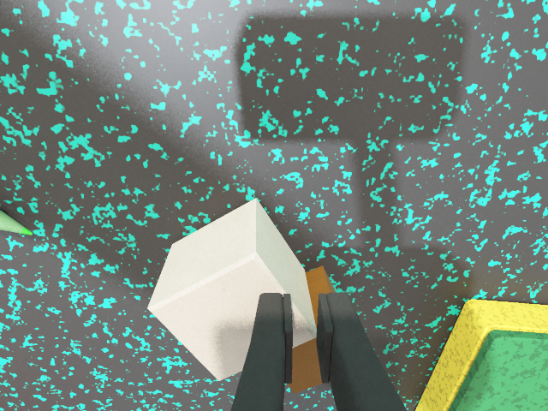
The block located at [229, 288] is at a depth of 12.2cm.
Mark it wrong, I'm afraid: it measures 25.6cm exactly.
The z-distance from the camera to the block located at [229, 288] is 25.6cm.
